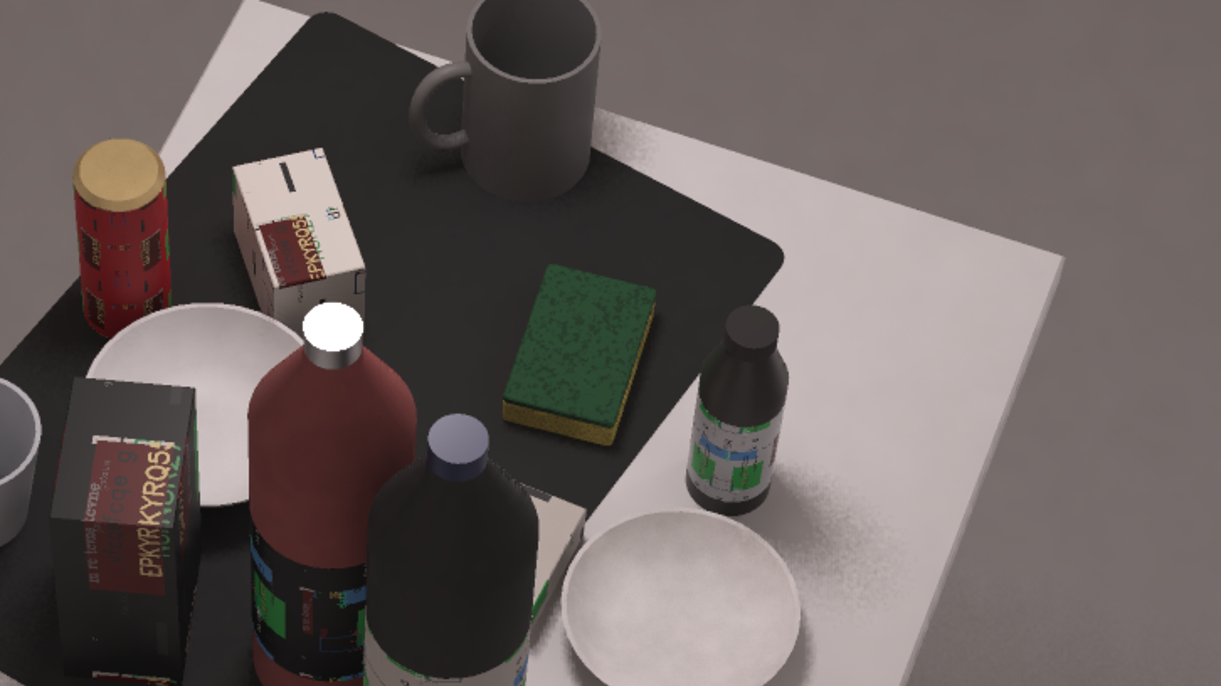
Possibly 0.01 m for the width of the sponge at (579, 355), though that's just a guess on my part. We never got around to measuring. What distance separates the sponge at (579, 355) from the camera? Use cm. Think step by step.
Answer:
Real size ≈ 6.9 cm
Opposite edges: (523, 336), (634, 372)
Size in the image = √((634 - 523)² + (372 - 336)²) = 117 px
Focal length ≈ 3930 px
Depth = focal length · real size / size in the image = 3930 · 6.9 / 117 = 231.8 cm
